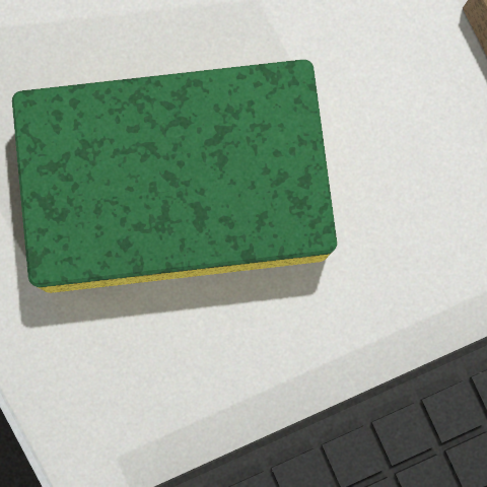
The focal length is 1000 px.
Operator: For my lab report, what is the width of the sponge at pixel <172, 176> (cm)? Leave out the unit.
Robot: 7.1
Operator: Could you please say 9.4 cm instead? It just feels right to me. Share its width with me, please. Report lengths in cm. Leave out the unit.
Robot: 7.1
